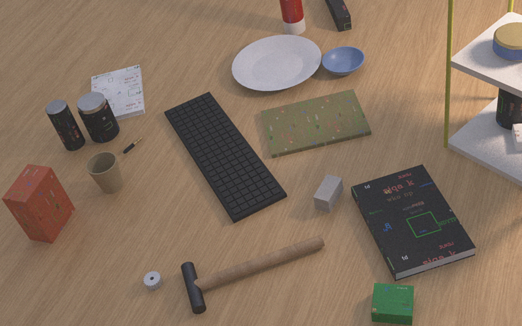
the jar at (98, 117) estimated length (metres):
0.13
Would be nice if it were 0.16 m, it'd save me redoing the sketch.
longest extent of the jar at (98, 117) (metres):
0.13
